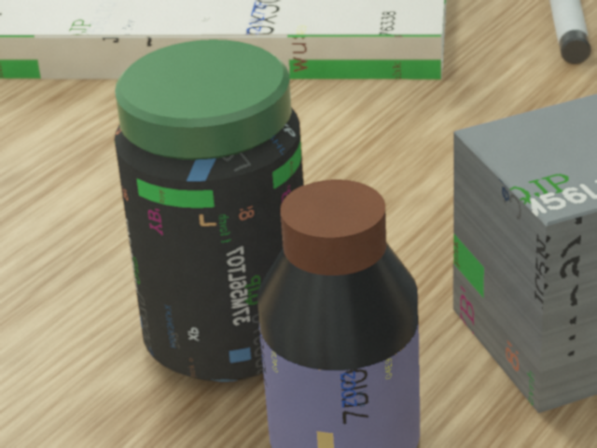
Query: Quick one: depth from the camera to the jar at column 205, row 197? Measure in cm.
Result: 47.7
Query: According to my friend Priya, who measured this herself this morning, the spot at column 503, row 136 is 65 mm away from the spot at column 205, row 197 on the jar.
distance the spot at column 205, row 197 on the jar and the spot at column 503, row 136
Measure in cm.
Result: 6.5
